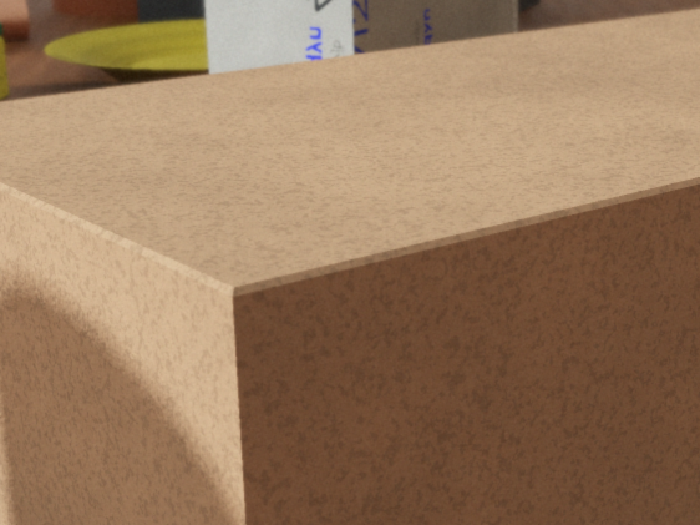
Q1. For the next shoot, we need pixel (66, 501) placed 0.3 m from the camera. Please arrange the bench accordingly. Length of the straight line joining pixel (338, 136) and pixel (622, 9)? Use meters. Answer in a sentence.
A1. I get 0.72 m.

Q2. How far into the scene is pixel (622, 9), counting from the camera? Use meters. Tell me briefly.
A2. Depth: 0.933 m.

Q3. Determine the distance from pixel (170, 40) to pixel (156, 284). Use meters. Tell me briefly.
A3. 0.607 m

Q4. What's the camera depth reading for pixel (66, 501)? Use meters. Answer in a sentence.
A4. The camera is 0.227 m from pixel (66, 501).

